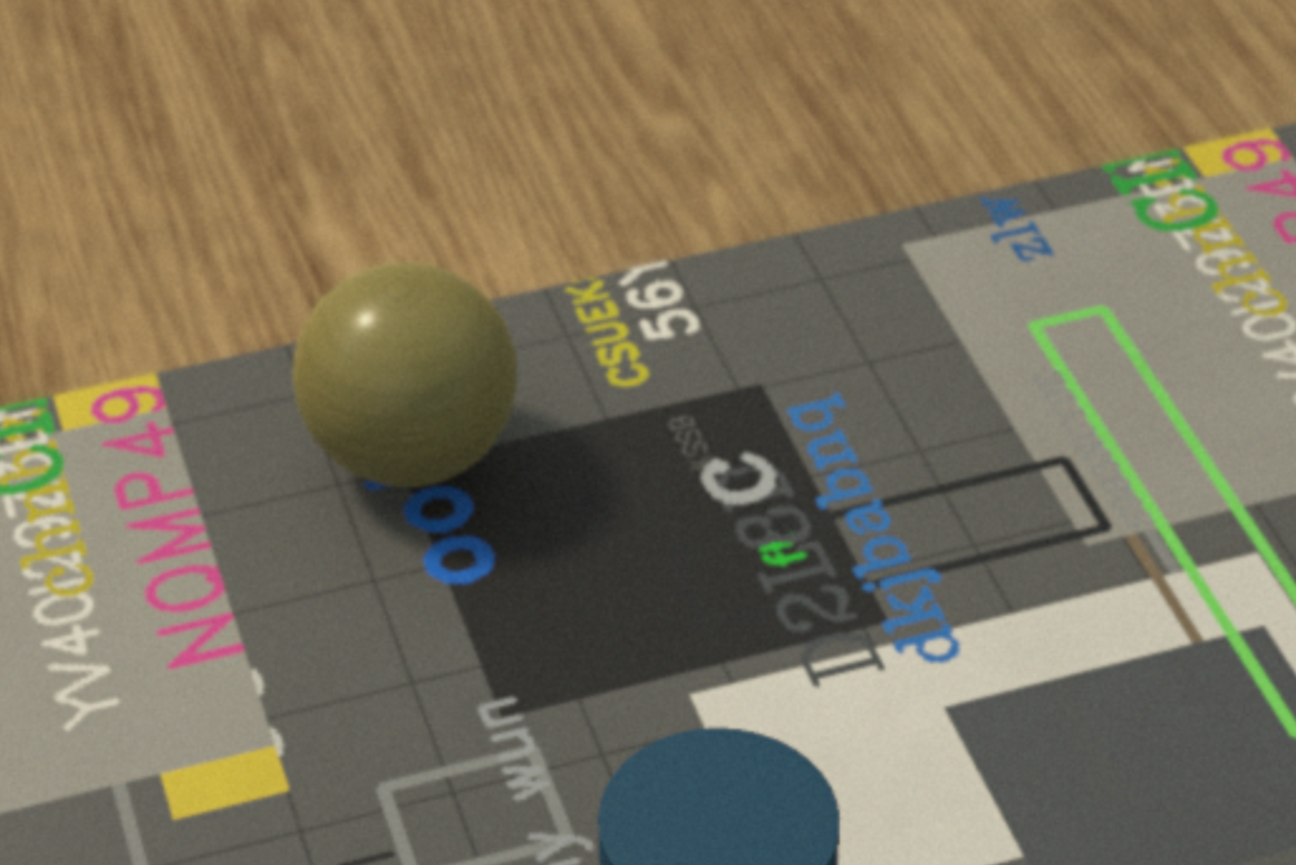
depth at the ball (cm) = 58.2
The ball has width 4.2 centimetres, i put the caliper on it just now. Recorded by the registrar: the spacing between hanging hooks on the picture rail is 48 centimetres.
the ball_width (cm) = 4.2
